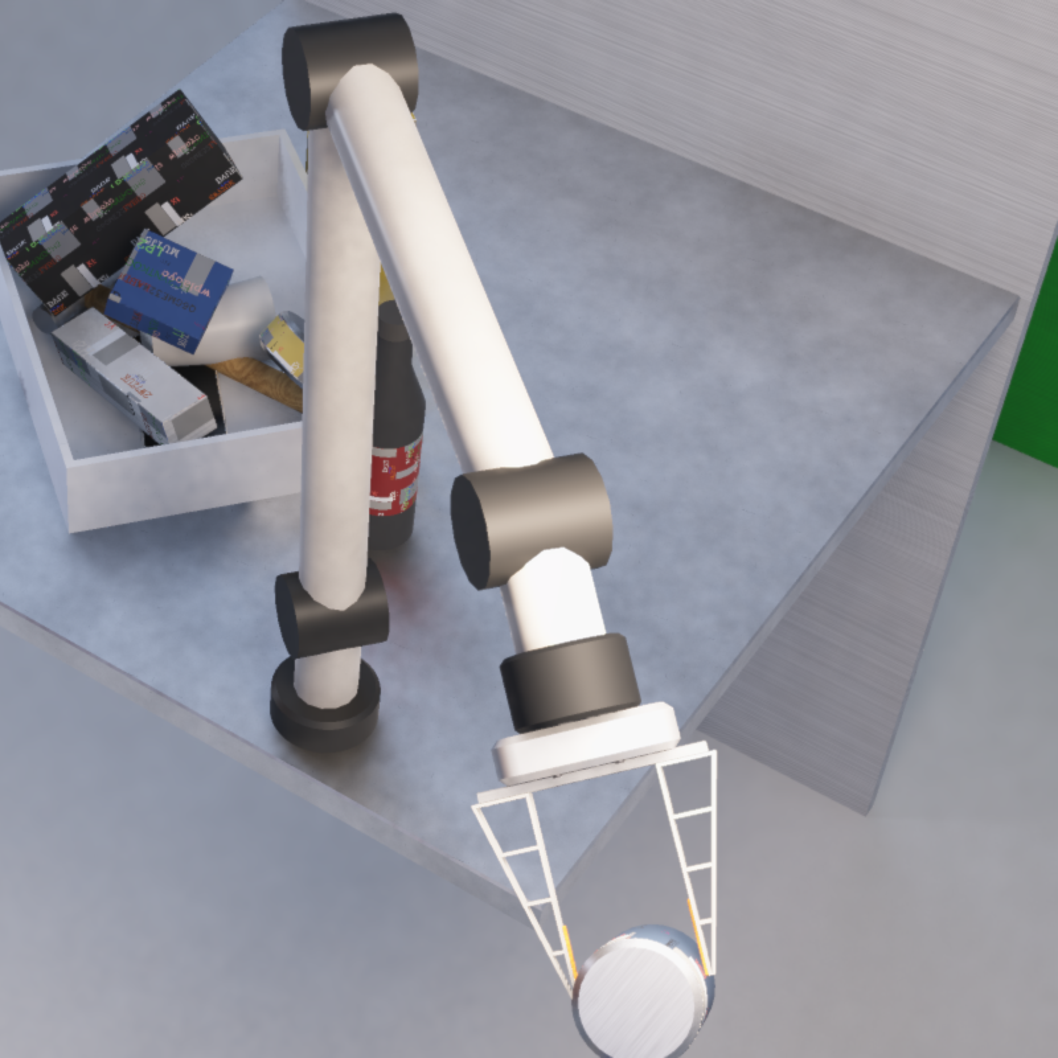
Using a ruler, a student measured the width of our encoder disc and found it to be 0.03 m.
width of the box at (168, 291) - 0.09 m
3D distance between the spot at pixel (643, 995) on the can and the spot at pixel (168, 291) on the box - 1.02 m
